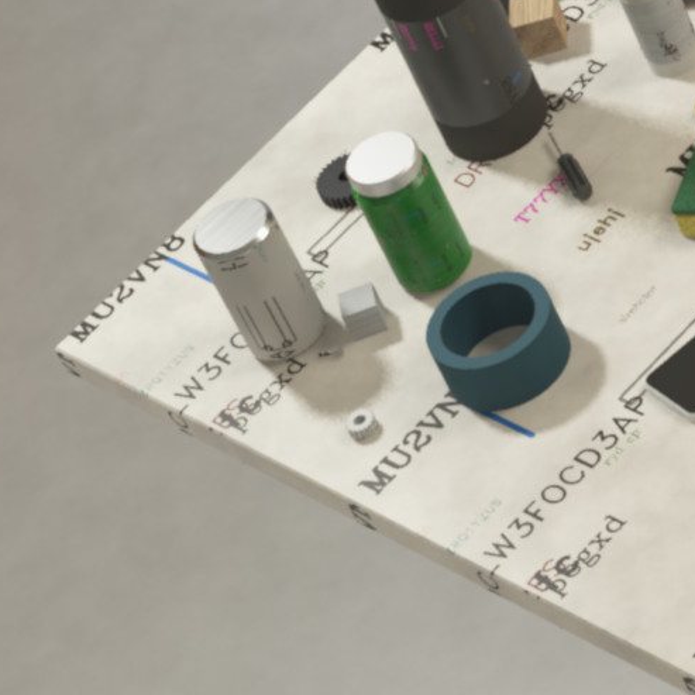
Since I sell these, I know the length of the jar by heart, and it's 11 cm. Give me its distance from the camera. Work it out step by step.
True size ~ 11.0 cm (from the question)
Opposite edges: (370, 137), (445, 286)
Size in the image = sqrt((445 - 370)**2 + (286 - 137)**2) = 167 px
Focal length ~ 4780 px
Distance from the camera = focal length * true size / size in the image = 4780 * 11.0 / 167 = 314.9 cm
